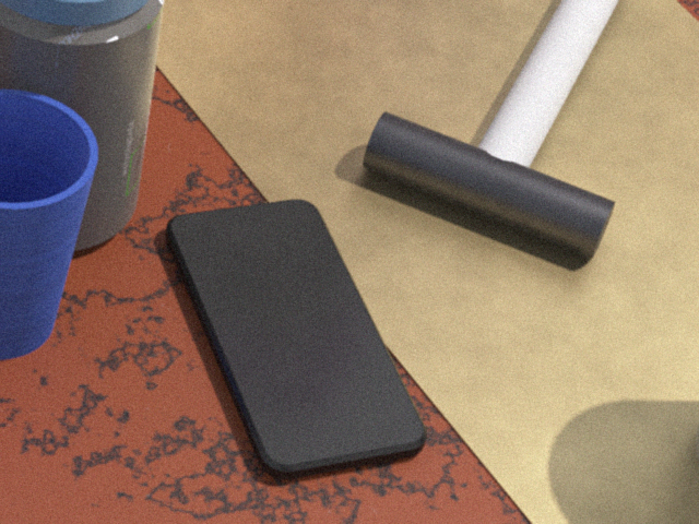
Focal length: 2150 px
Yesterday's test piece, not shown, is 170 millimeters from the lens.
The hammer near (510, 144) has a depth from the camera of 959 millimeters.
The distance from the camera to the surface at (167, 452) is 836 millimeters.
